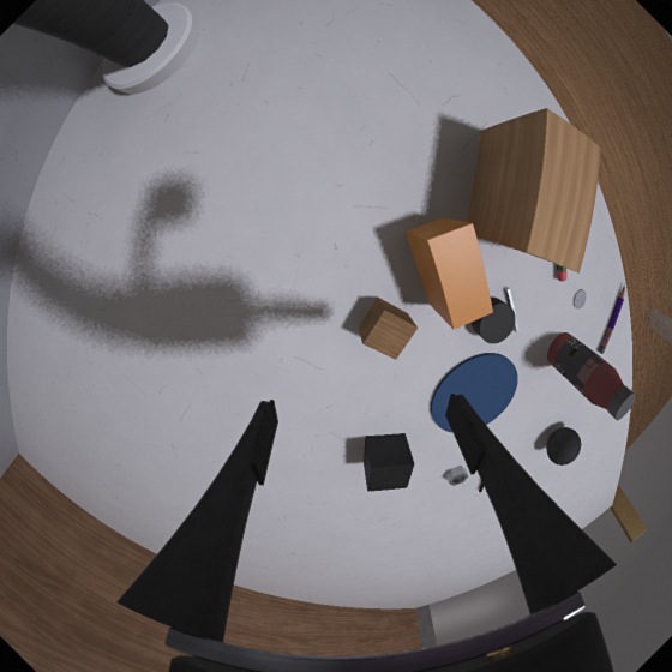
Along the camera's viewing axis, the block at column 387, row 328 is 19.6 centimeters out.
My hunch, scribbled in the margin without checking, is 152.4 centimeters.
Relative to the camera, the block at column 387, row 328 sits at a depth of 19.6 centimeters.
